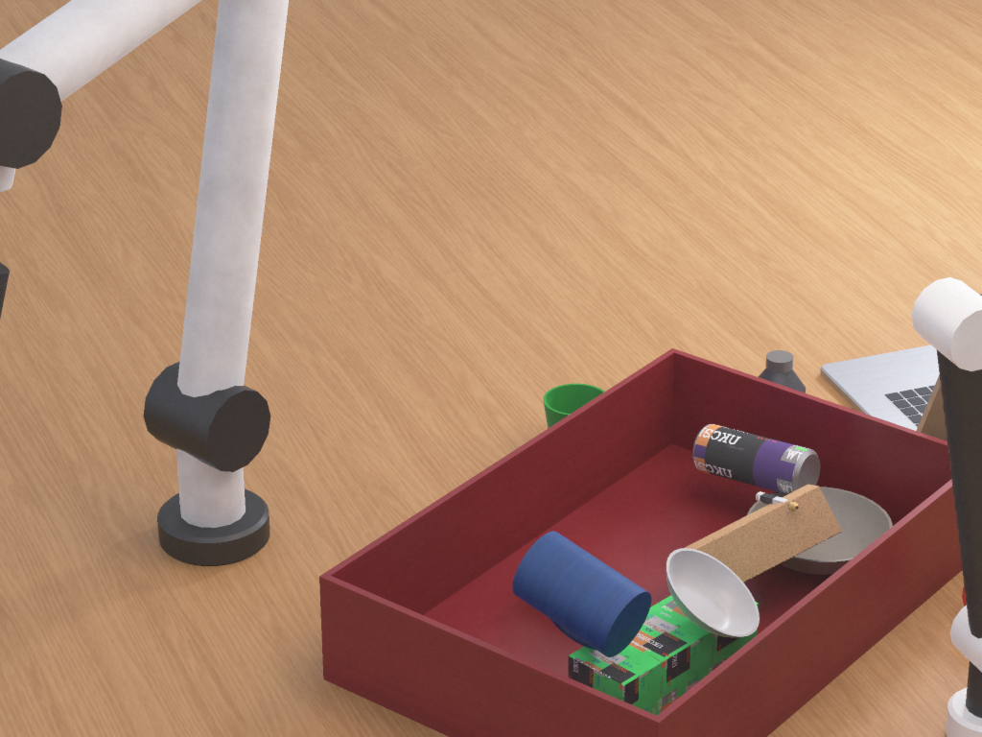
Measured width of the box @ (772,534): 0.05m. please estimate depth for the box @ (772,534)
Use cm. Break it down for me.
Physical size: about 5.0 cm (given)
Opposite edges: (750, 513), (776, 565)
Size in pixels = sqrt((776 - 750)^2 + (565 - 513)^2) = 58 px
Focal length: about 2760 px
Distance = focal length * physical size / size in pixels = 2760 * 5.0 / 58 = 237.9 cm
